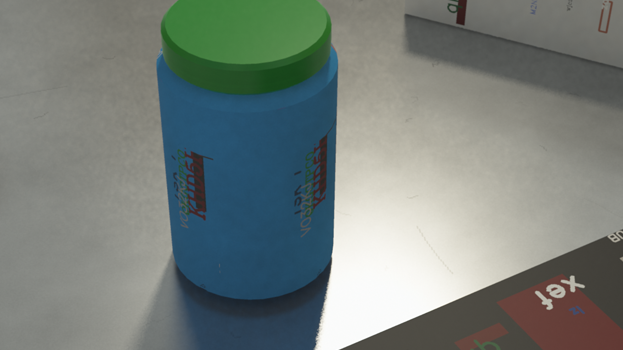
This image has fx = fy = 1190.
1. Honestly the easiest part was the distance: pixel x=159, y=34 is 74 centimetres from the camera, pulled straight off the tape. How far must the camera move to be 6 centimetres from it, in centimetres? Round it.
68
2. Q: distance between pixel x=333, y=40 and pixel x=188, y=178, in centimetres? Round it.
25
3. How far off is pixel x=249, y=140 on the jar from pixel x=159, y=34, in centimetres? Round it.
27
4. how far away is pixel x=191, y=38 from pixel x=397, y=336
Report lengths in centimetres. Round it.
15
